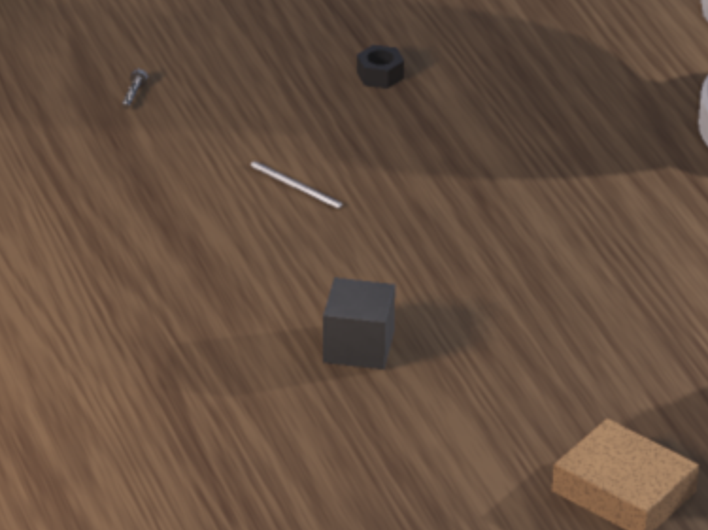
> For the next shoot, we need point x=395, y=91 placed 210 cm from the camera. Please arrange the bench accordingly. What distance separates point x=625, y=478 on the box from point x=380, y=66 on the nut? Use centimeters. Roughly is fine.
50
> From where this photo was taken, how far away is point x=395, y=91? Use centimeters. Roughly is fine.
231
